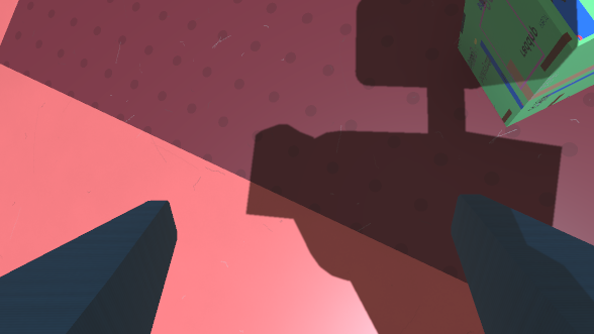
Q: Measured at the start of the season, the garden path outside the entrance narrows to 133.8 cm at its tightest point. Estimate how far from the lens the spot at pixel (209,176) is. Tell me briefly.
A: The camera is 21.2 cm from the spot at pixel (209,176).
